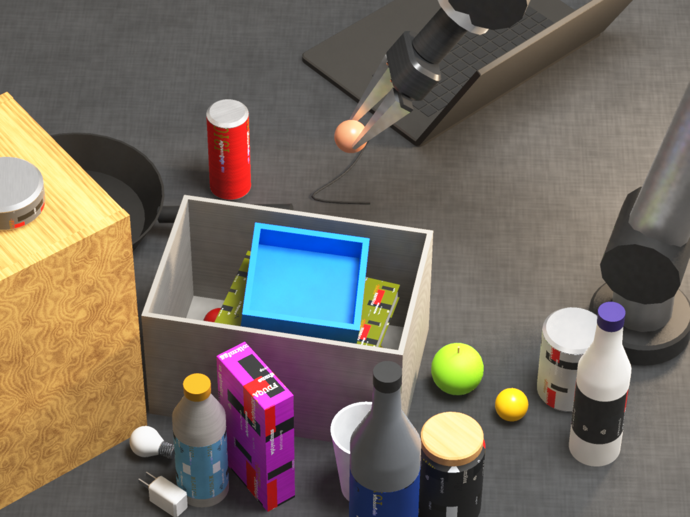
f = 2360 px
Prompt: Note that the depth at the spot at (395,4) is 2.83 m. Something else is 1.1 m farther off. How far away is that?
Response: It works out to 3.93 m.

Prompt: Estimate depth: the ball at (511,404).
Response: The distance from the camera to the ball at (511,404) is 2.36 m.

